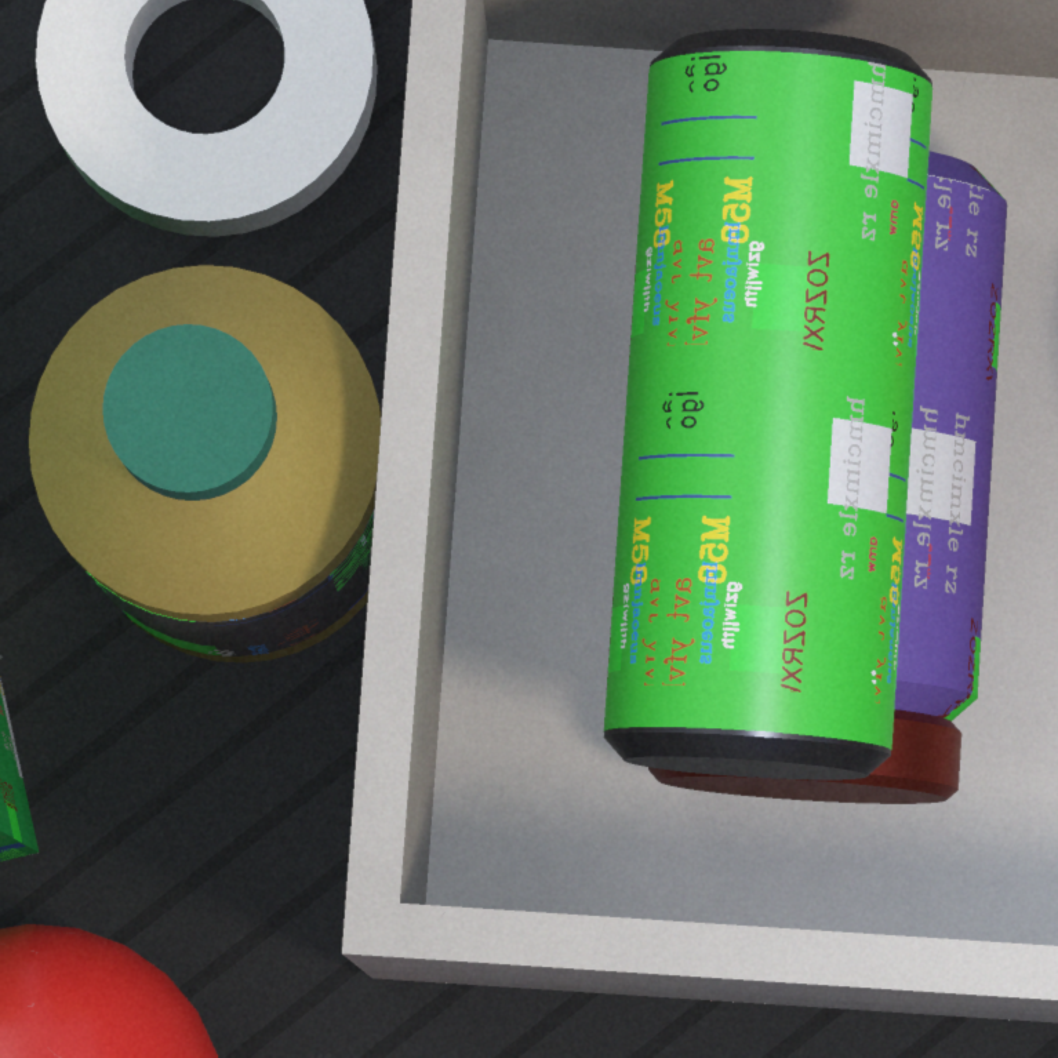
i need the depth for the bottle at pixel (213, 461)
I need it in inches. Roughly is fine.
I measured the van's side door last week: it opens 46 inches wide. 41 inches
